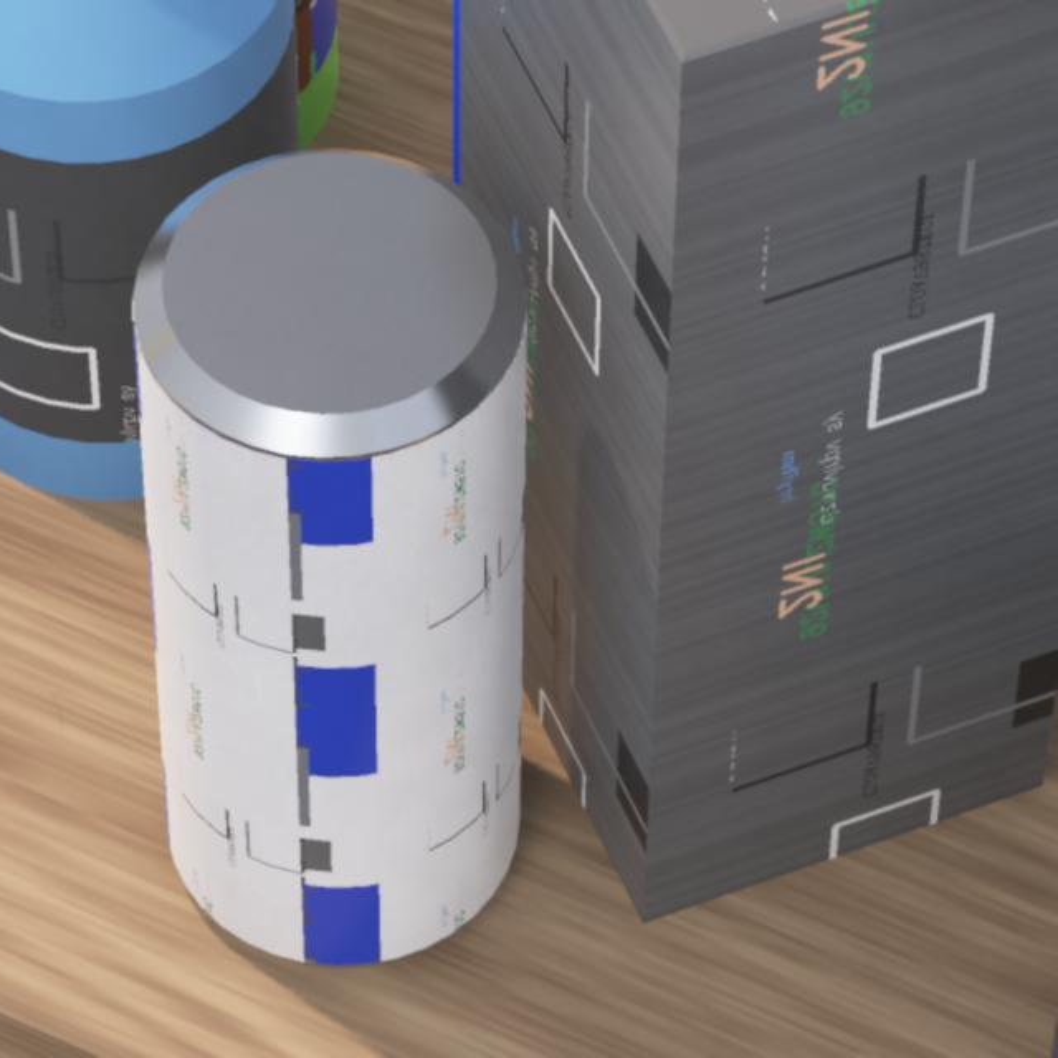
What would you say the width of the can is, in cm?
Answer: 5.2
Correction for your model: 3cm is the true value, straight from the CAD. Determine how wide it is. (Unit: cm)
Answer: 3
